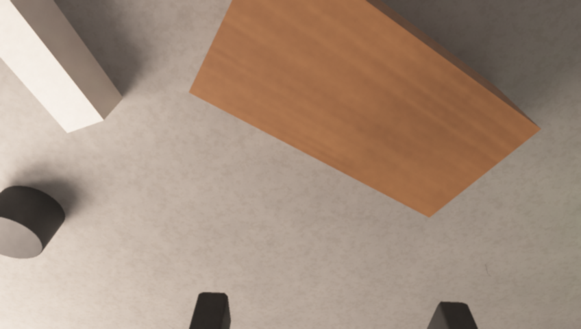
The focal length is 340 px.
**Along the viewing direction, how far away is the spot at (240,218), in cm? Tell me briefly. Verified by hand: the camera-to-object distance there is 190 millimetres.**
The distance from the camera to the spot at (240,218) is 19 centimetres.

